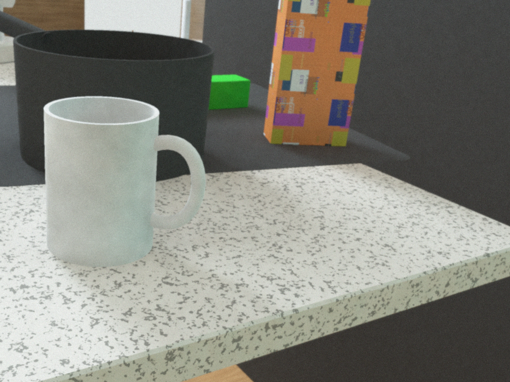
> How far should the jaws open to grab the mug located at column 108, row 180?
Looks like 10.9cm.
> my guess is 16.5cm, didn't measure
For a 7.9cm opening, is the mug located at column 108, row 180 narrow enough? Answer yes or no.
No.
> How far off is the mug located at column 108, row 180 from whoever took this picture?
It's about 40.8cm away.
